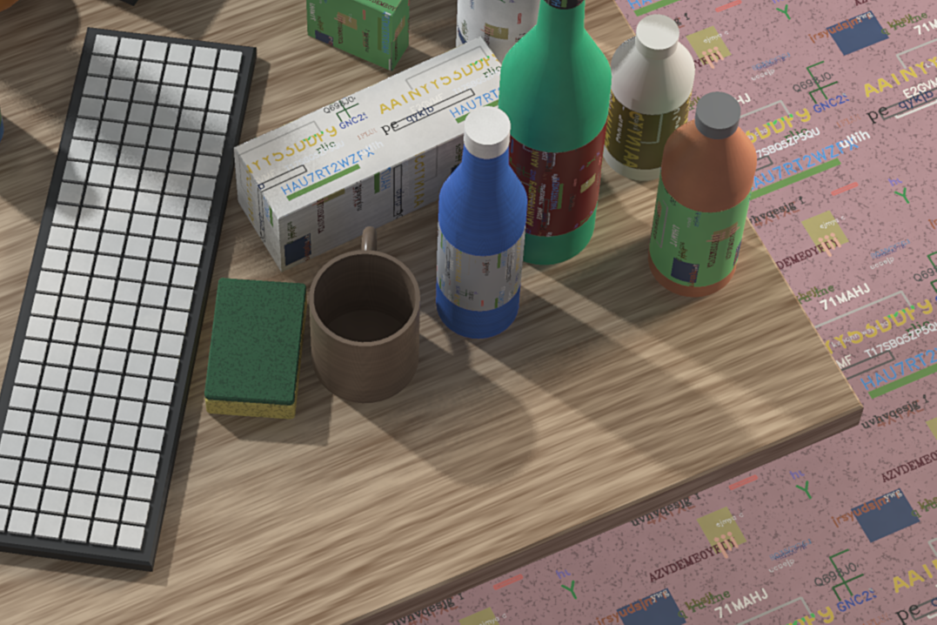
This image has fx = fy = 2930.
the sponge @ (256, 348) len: 10 cm
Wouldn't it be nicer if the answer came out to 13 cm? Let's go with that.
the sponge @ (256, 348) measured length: 10 cm
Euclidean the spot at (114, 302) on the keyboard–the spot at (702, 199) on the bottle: 43 cm
